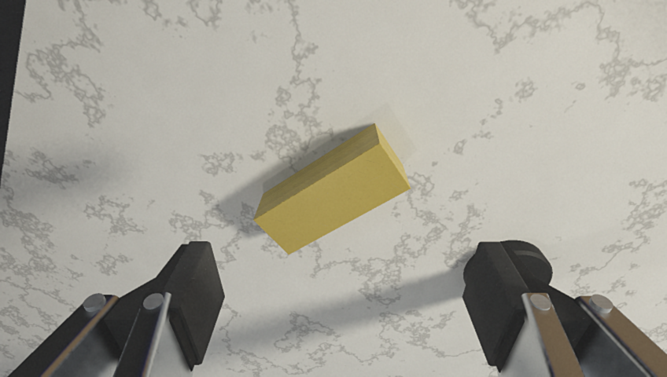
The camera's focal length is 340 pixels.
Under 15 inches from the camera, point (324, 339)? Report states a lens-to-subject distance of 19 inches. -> No
